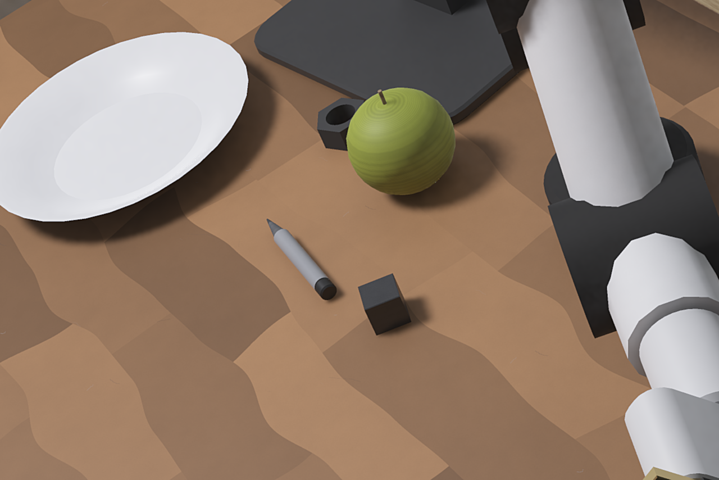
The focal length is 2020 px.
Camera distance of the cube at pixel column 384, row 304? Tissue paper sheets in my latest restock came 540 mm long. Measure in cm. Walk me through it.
Real size: about 2.4 cm
Edges: (365, 312), (402, 297)
Apparent size = sqrt((402 - 365)^2 + (312 - 297)^2) = 40 px
Depth = focal length * real size / apparent size = 2020 * 2.4 / 40 = 121.2 cm
